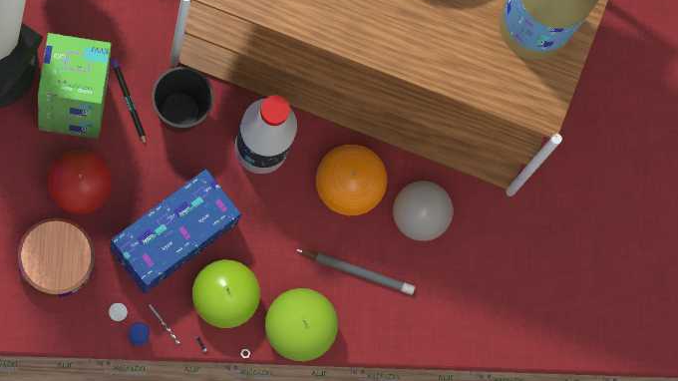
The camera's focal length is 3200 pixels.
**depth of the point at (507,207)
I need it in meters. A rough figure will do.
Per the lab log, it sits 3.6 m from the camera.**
3.6 m

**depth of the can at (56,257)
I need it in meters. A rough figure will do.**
3.5 m

